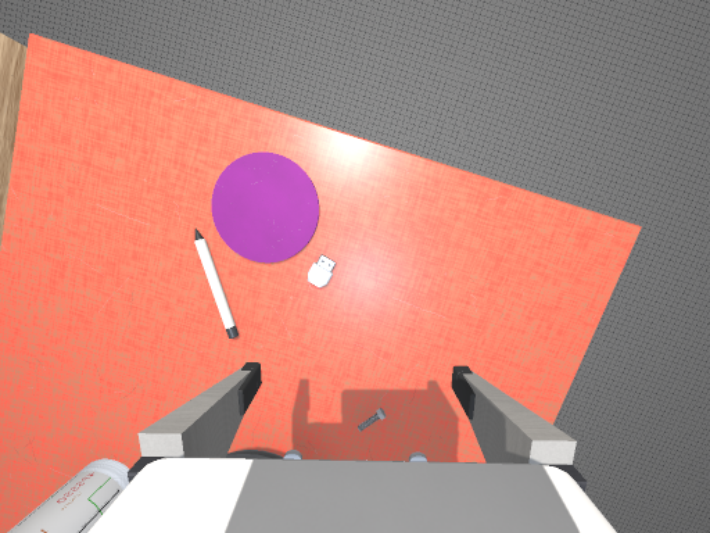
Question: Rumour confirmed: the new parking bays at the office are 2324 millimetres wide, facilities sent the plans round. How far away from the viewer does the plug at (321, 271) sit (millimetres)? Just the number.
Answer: 246

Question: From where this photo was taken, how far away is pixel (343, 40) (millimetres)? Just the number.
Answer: 1029

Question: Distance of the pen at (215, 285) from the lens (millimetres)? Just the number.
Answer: 250

